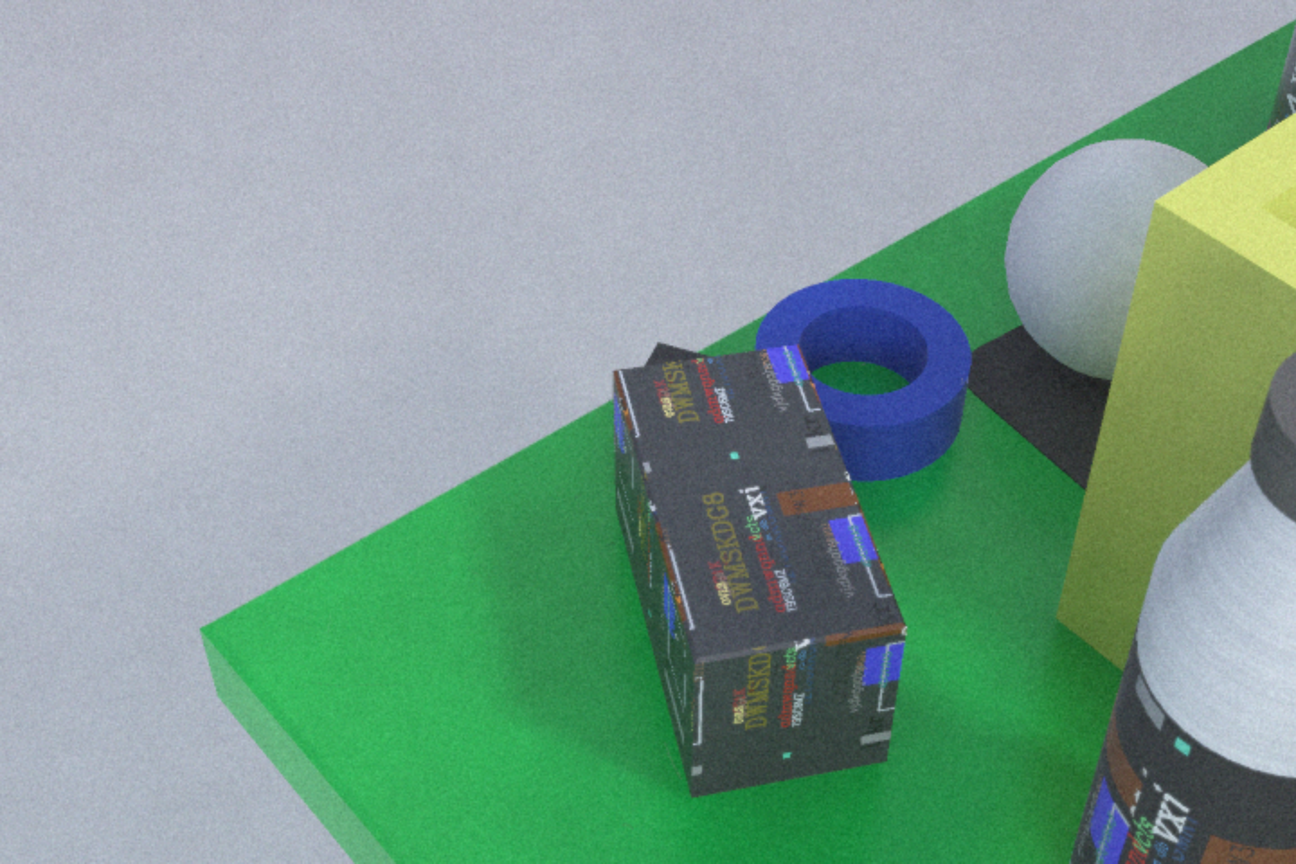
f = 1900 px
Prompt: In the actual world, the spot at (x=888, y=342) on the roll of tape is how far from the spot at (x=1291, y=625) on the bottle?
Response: roughly 21 cm

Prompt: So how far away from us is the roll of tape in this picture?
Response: roughly 48.1 cm

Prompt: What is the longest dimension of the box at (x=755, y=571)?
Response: roughly 9.3 cm

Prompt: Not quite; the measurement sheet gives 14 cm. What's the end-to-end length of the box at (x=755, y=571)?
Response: 14 cm

